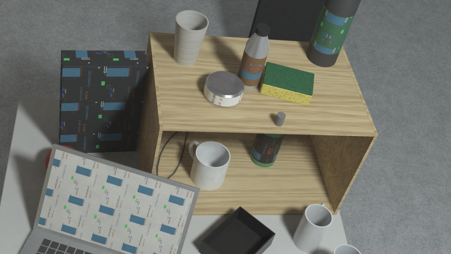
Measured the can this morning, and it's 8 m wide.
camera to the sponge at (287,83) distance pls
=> 149 centimeters.
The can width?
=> About 8 centimeters, going by the photo. Is 8 m a typo?
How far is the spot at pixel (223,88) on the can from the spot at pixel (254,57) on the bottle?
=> 9 centimeters.
